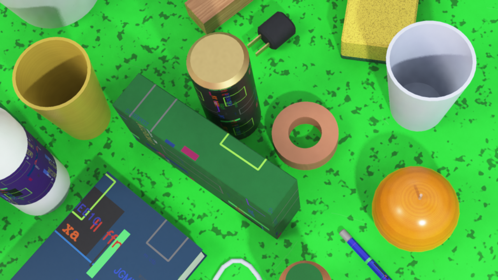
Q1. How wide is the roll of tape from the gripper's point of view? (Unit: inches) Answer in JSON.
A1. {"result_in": 2.5}

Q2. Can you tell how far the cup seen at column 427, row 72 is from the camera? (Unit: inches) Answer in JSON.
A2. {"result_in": 28.8}

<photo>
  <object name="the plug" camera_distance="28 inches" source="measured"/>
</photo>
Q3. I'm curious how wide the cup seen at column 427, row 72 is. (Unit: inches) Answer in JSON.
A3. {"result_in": 2.7}

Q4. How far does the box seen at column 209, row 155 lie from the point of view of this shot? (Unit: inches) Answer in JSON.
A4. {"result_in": 23.8}

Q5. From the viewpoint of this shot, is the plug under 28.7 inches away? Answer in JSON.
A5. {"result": true}

